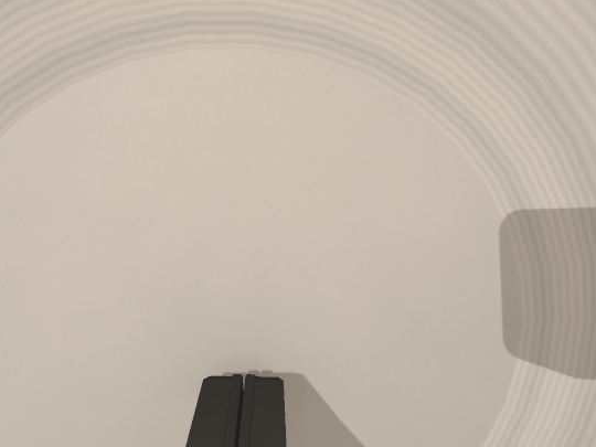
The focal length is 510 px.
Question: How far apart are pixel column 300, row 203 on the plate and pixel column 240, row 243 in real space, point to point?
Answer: It comes to 15 millimetres.

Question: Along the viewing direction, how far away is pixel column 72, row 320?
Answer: Looks like 106 millimetres.

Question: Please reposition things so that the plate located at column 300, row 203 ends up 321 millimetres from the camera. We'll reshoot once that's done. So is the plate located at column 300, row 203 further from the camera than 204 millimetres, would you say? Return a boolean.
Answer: False

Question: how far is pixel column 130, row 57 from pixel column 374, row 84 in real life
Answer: I get 46 millimetres.

